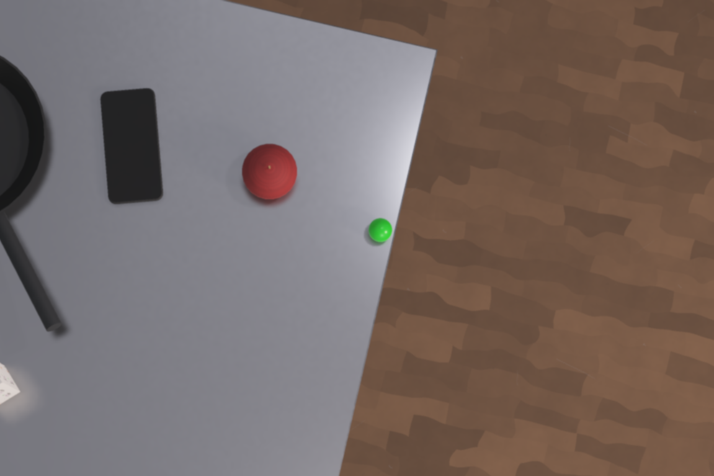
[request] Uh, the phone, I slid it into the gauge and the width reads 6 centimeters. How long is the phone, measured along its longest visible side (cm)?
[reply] 13
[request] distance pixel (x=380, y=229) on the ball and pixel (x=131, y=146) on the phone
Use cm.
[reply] 29
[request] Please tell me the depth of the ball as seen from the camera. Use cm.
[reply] 270
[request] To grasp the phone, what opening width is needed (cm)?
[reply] 6
